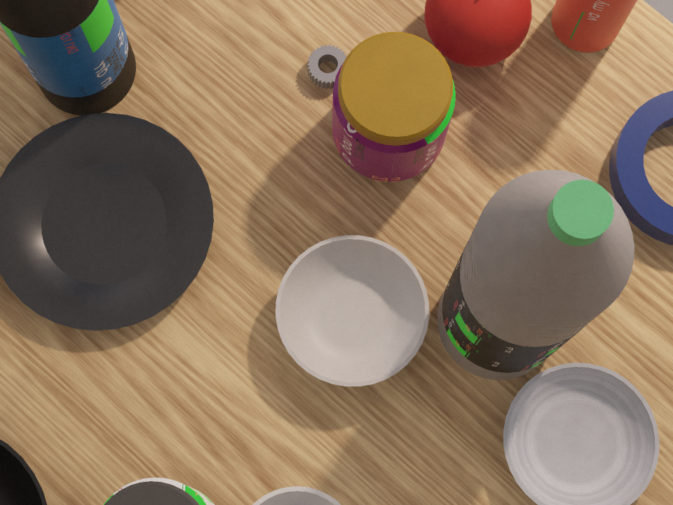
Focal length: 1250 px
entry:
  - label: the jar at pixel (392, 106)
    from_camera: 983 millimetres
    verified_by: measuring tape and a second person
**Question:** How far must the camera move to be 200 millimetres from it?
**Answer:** 783 millimetres.

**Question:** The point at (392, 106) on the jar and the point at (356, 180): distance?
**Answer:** Approximately 117 millimetres.

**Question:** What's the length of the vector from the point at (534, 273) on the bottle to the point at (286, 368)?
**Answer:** Approximately 343 millimetres.

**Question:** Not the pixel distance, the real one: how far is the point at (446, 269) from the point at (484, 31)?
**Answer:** Approximately 202 millimetres.

